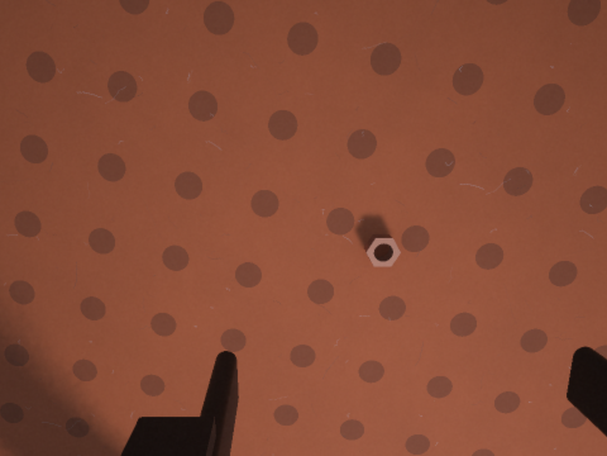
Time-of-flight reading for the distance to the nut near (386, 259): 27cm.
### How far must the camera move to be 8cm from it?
19cm

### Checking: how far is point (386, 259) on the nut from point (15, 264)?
25.1cm

